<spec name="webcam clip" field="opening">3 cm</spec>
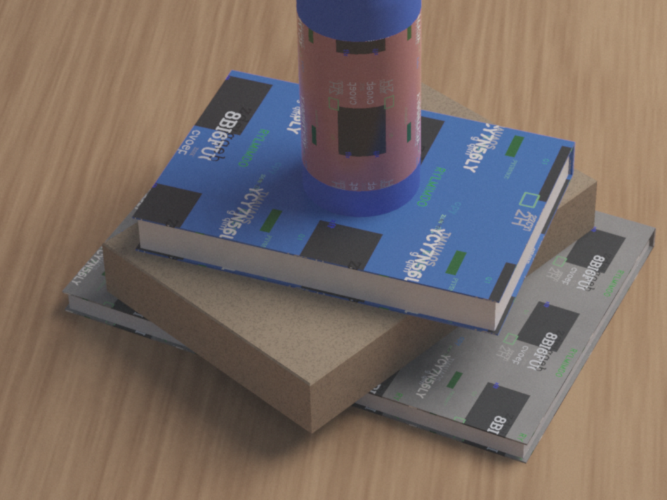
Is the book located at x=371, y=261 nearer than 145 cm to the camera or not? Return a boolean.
true
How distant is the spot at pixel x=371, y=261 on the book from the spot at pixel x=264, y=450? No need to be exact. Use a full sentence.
The distance from the spot at pixel x=371, y=261 on the book to the spot at pixel x=264, y=450 is 9 cm.
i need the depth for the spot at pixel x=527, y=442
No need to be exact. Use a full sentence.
The range from the camera to the spot at pixel x=527, y=442 is 99 cm.
